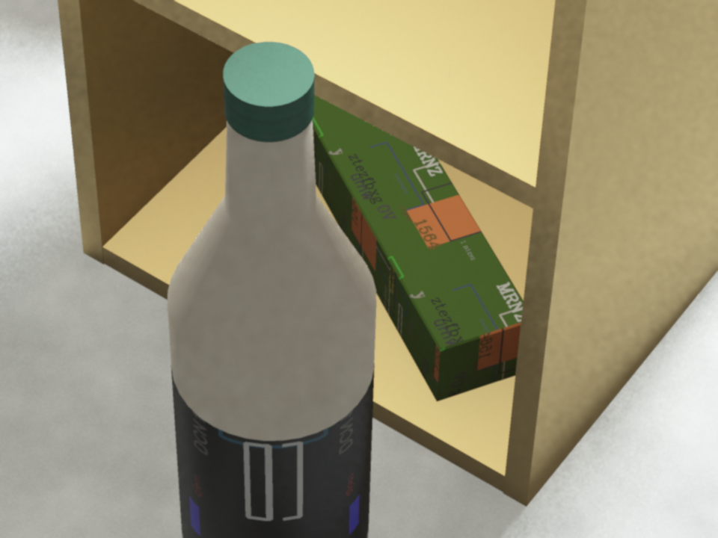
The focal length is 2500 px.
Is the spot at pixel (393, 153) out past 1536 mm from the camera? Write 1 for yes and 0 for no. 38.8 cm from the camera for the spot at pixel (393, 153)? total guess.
0.
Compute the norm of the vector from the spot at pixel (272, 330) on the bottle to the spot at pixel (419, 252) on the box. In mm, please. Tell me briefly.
Straight line: 238 mm.
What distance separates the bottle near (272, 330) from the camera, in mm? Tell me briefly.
Somewhere near 873 mm.
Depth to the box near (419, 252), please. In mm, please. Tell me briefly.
Close to 1102 mm.
